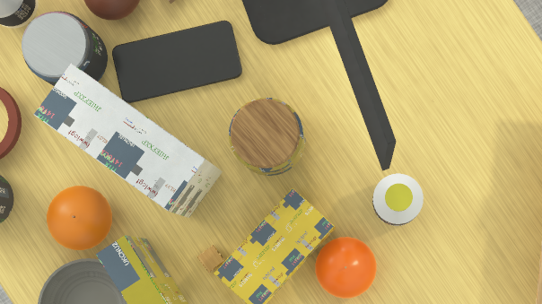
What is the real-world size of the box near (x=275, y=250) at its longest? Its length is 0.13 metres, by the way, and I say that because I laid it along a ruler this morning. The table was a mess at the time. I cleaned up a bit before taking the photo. It's 0.13 metres long.
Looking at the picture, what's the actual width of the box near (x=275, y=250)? 0.07 metres
